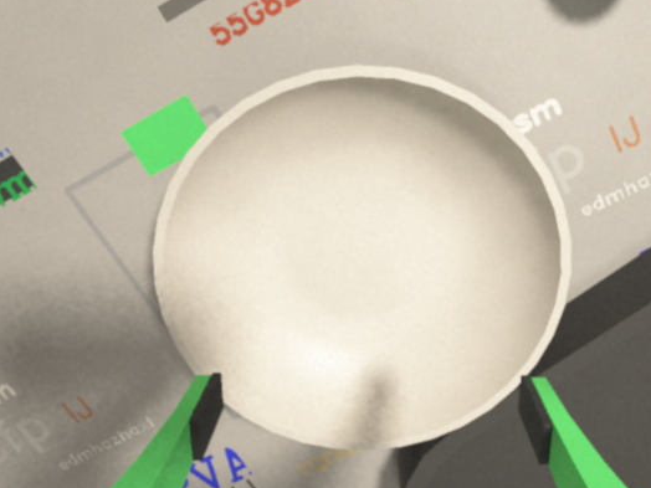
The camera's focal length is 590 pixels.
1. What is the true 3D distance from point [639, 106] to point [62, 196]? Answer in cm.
Approximately 20.1 cm.
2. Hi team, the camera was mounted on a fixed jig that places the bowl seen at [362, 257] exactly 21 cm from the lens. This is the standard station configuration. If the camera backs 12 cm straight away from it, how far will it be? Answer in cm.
33 cm.
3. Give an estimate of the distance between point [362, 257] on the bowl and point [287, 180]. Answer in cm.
Approximately 3.8 cm.
